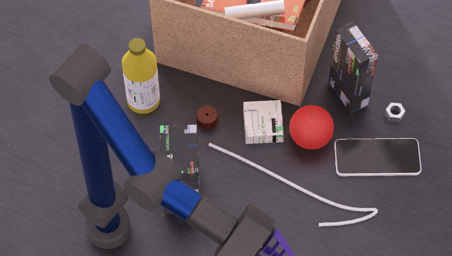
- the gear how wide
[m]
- 0.04 meters
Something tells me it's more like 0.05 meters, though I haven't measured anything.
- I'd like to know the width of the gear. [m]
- 0.04 meters
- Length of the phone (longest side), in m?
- 0.16 meters
